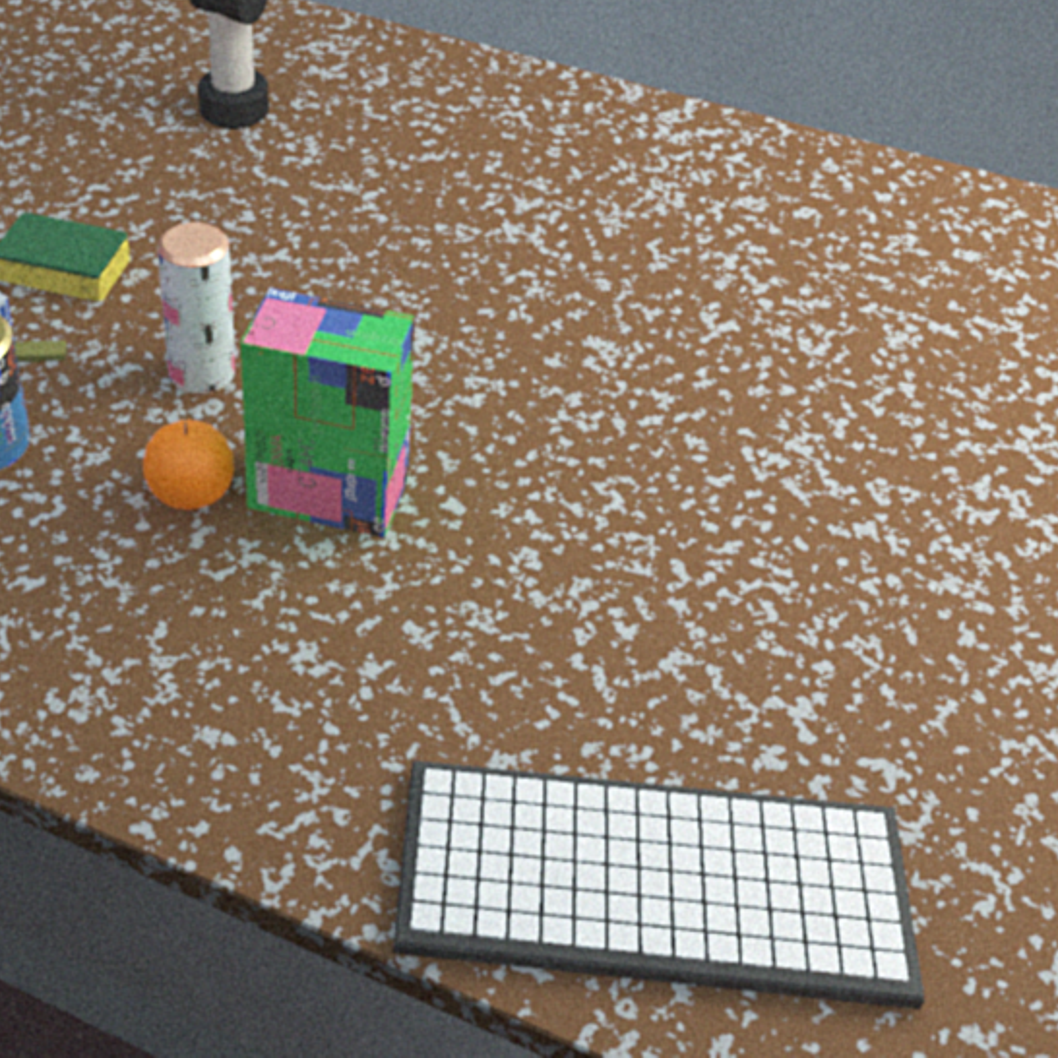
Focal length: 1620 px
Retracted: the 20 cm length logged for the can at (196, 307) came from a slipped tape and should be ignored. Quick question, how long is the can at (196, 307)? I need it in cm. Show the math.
Distance from the camera ≈ 124.8 cm
Endpoints: (191, 223), (203, 391)
Apparent size = √((203 − 191)² + (391 − 223)²) = 168 px
True size = distance from the camera × apparent size ÷ focal length = 124.8 × 168 ÷ 1620 = 12.9 cm
